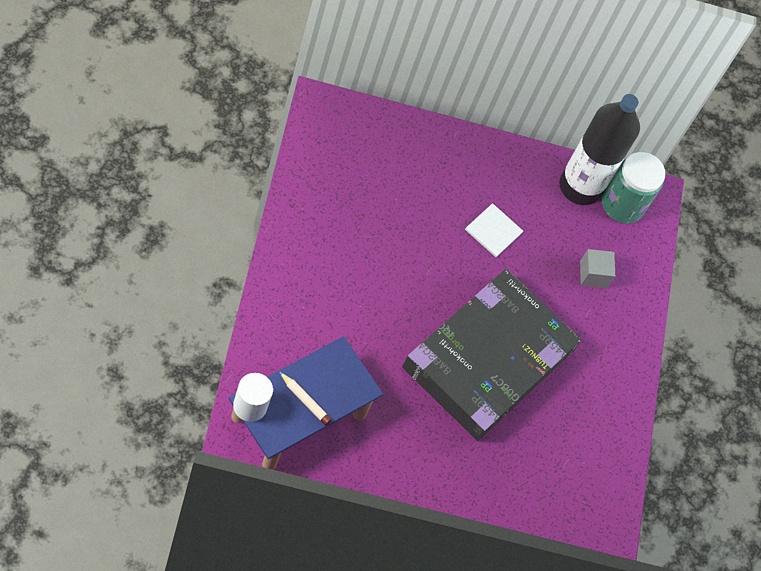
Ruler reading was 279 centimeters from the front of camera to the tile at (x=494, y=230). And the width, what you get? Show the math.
Distance ~ 279.0 cm (as stated)
Edges: (478, 216), (509, 244)
Apparent size = sqrt((509 - 478)**2 + (244 - 216)**2) = 42 px
Focal length ~ 1760 px
Physical size = distance * apparent size / focal length = 279.0 * 42 / 1760 = 6.7 cm
